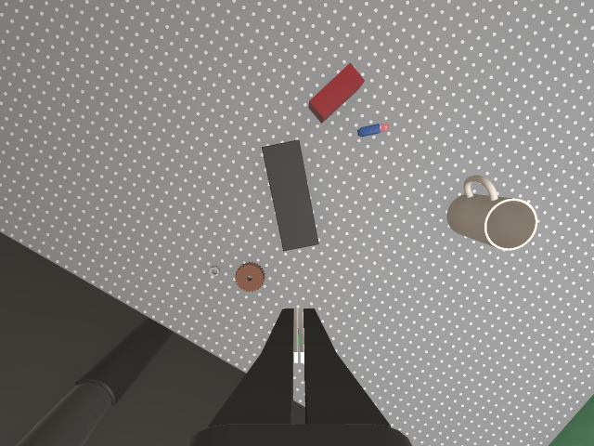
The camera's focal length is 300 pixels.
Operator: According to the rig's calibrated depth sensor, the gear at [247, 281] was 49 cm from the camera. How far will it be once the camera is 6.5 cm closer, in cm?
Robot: 42.5 cm
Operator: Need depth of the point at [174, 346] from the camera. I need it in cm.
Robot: 72.8 cm
